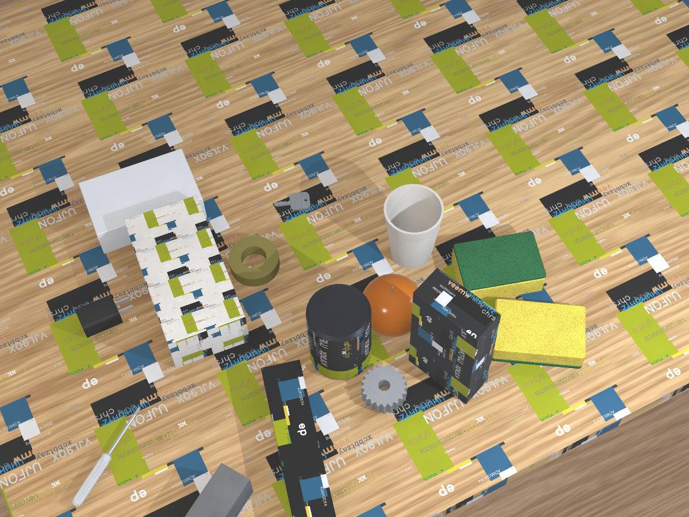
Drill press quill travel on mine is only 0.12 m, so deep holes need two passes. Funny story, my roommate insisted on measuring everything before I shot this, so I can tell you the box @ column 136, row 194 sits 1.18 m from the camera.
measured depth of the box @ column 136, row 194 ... 1.18 m
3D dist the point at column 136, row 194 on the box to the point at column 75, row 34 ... 0.28 m
